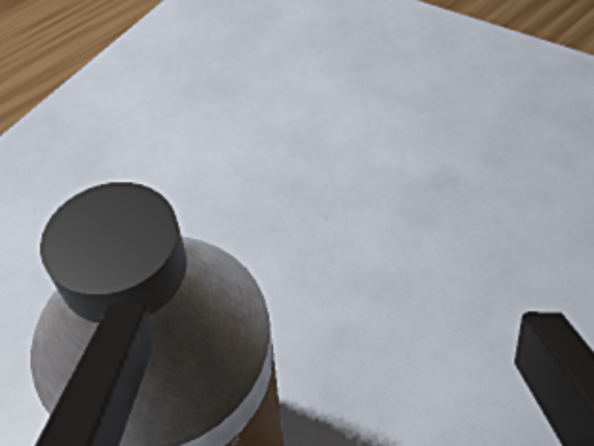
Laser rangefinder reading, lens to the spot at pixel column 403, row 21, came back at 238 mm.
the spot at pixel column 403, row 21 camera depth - 238 mm
